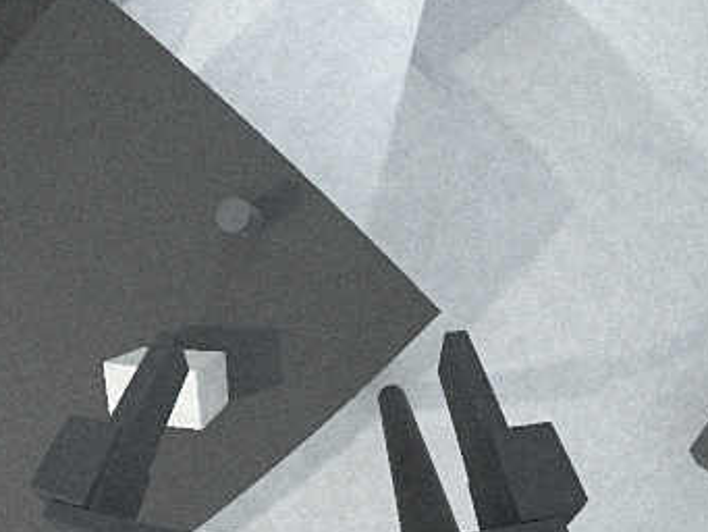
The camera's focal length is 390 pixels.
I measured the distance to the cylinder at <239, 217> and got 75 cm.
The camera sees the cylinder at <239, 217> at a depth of 75 cm.
